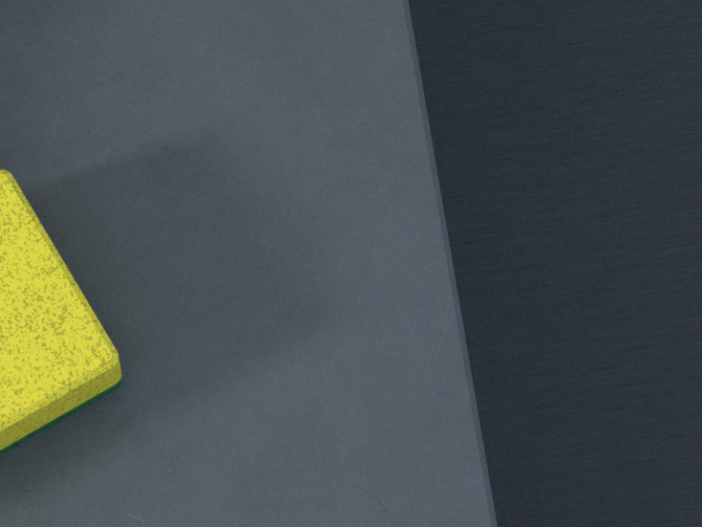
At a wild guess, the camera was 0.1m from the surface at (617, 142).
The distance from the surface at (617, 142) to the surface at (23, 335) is 0.8m.
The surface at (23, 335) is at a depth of 1.6m.
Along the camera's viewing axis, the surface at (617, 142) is 2.3m out.
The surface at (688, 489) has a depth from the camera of 2.3m.
